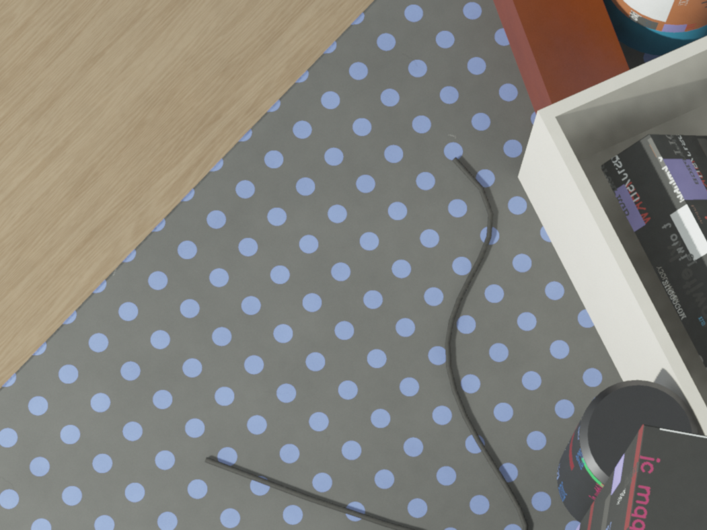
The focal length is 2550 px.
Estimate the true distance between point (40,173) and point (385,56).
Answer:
Measured in 3D, the distance from point (40,173) to point (385,56) is 3.2 feet.
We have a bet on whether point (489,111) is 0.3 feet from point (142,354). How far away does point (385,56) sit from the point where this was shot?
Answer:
Measured from the camera, point (385,56) is 5.2 feet away.
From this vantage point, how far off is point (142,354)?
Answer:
The distance from the camera to point (142,354) is 5 feet.
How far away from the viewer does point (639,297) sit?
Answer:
The z-distance from the camera to point (639,297) is 4.7 feet.
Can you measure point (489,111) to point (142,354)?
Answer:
A straight line from point (489,111) to point (142,354) would be 0.9 feet long.
